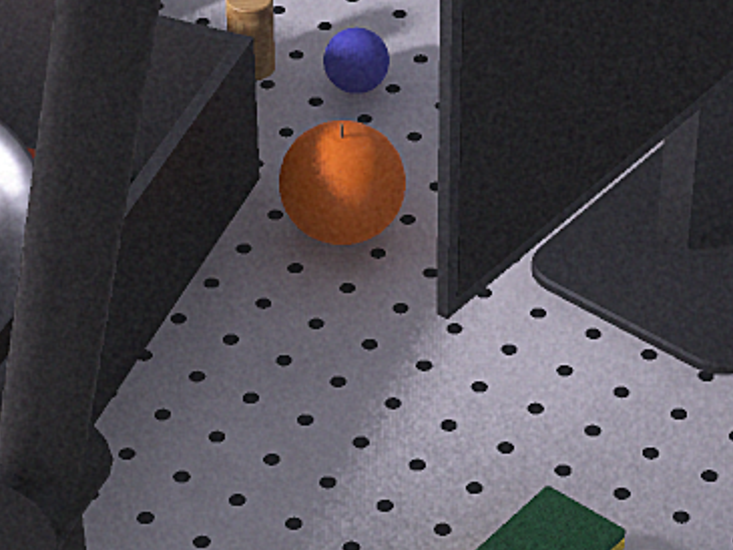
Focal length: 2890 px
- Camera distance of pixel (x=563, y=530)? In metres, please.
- 1.68 m
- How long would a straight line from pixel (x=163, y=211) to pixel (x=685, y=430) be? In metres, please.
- 0.36 m
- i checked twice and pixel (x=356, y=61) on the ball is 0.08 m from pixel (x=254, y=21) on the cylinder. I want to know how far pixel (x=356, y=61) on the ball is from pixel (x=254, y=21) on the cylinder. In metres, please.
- 0.08 m
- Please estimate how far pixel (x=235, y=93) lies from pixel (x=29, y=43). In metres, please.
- 0.17 m
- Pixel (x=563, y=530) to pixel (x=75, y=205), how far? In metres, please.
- 0.45 m
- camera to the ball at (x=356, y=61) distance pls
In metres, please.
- 2.08 m
